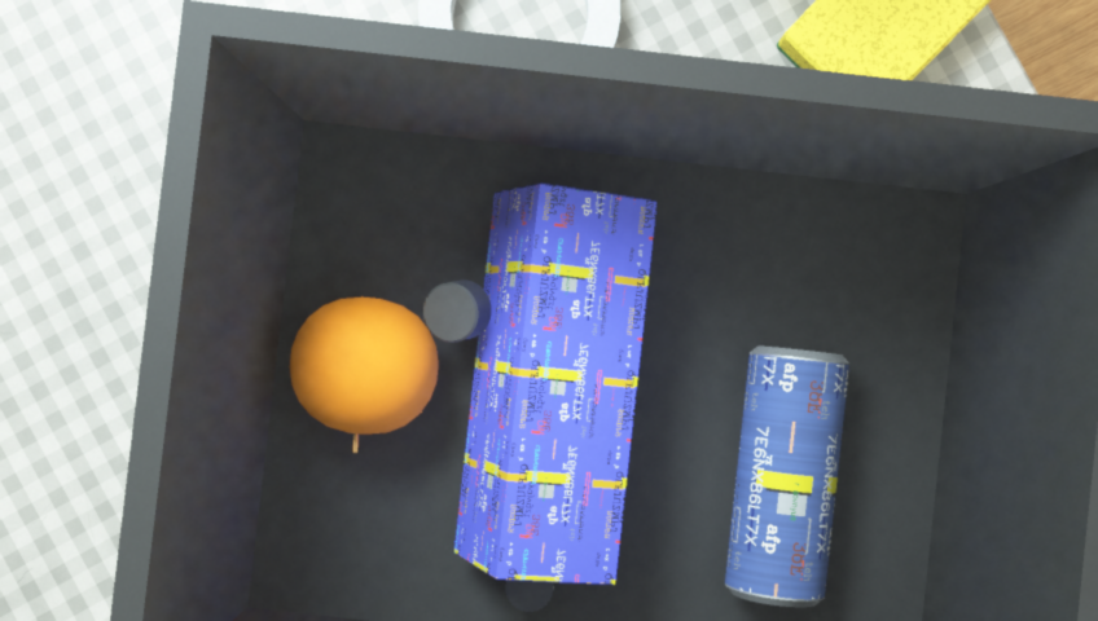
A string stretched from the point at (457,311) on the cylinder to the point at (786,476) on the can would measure 19.2 cm.
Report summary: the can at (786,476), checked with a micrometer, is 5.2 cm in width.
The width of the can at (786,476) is 5.2 cm.
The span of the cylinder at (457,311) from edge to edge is 3.5 cm.
